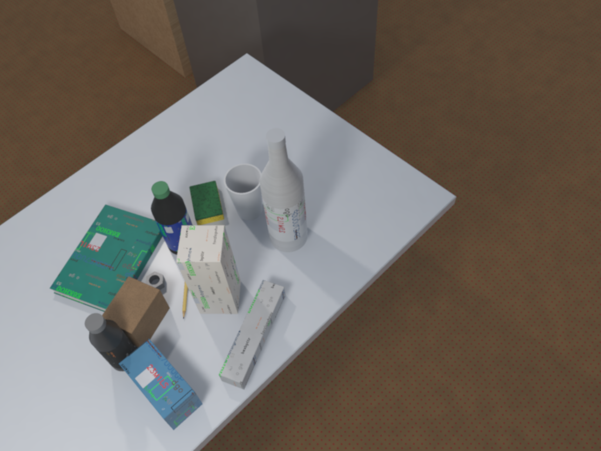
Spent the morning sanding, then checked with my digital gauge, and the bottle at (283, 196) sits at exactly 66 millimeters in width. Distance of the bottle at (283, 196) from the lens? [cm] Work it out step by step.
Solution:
Actual size ~ 6.6 cm (given)
Edges: (261, 191), (303, 188)
Apparent size = sqrt((303 - 261)**2 + (191 - 188)**2) = 42 px
Focal length ~ 600 px
Distance = focal length * actual size / apparent size = 600 * 6.6 / 42 = 94.3 cm
